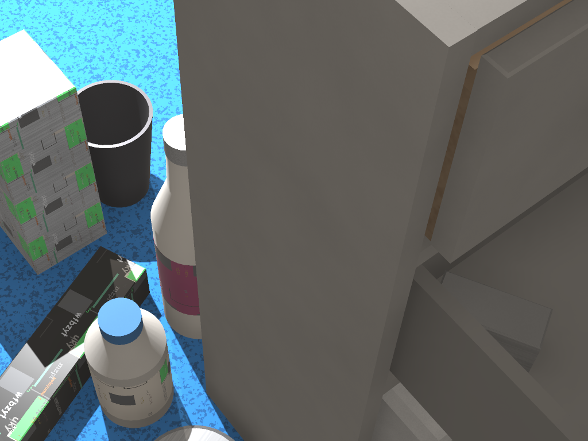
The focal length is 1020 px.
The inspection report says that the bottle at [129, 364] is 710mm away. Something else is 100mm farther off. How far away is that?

Going by the figure you gave, it's 810mm.

